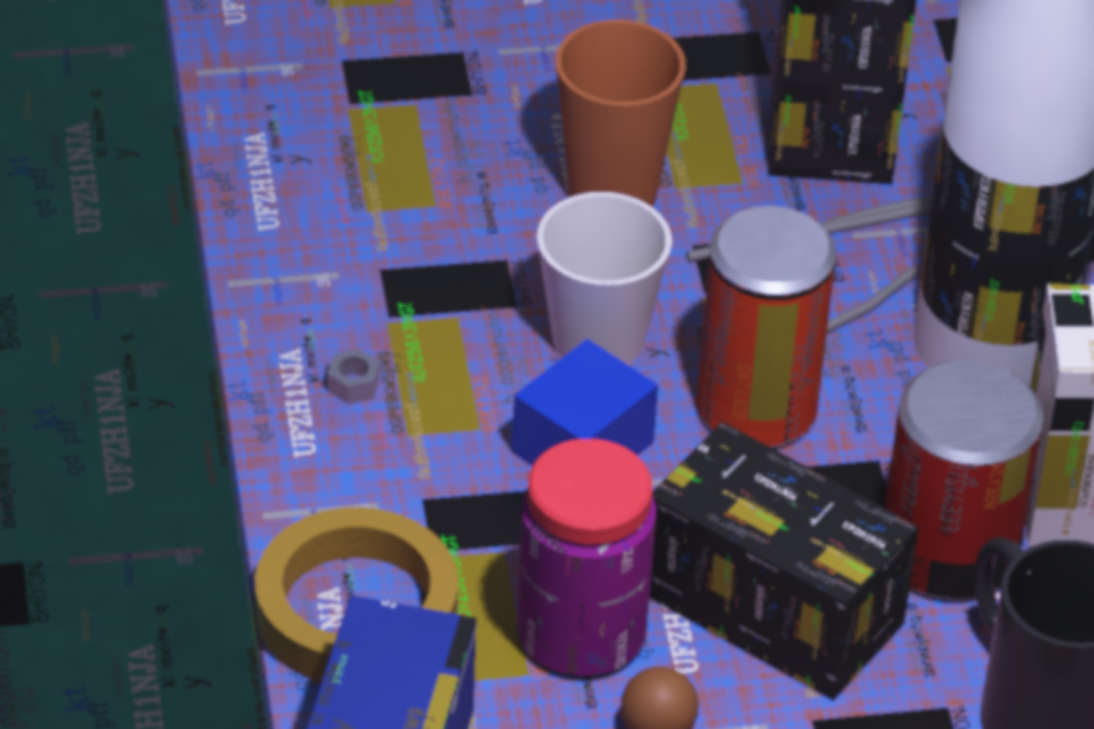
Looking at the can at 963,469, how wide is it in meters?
About 0.07 meters.

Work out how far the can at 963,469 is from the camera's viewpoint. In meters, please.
Close to 2.08 meters.

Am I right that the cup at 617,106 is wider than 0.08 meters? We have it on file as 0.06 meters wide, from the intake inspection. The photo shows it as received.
no

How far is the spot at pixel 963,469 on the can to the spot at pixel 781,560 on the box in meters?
It comes to 0.1 meters.

